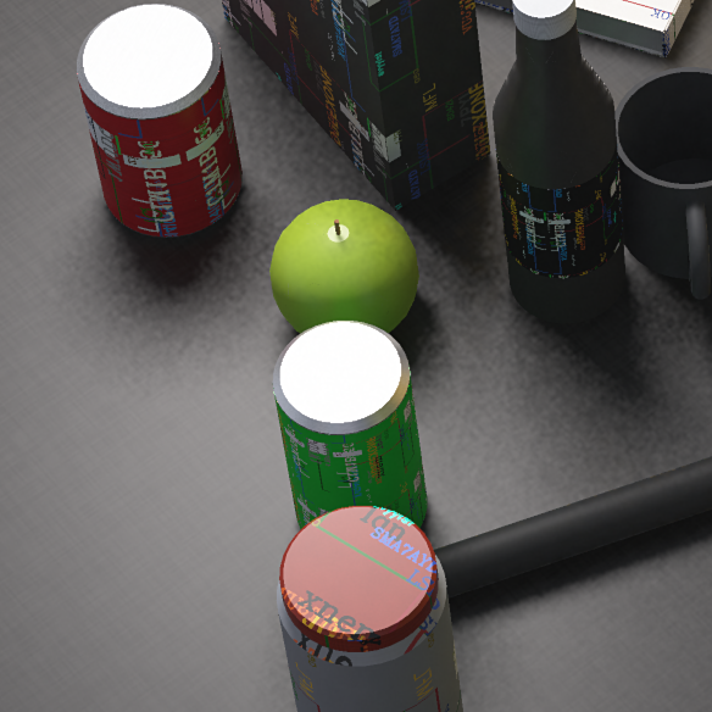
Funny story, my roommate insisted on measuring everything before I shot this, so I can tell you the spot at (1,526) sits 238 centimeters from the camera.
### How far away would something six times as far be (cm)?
1428 centimeters

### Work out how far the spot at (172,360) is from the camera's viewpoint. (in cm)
About 243 centimeters

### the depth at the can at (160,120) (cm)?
About 239 centimeters

